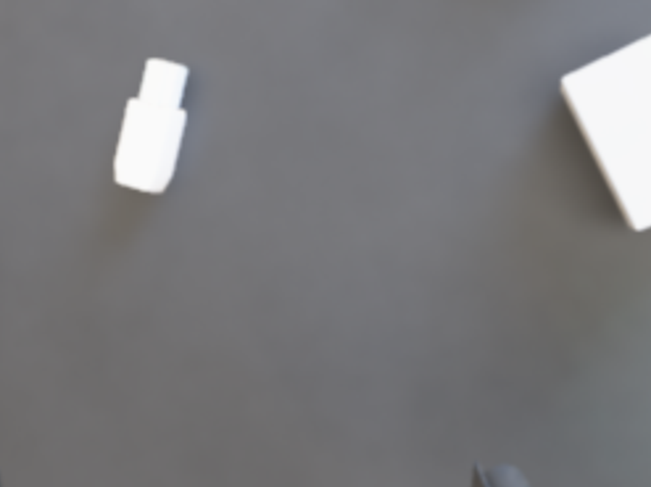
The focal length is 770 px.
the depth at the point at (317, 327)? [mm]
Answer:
263 mm
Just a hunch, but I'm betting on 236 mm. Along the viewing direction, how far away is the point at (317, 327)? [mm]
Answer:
263 mm
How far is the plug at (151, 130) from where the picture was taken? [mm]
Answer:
260 mm
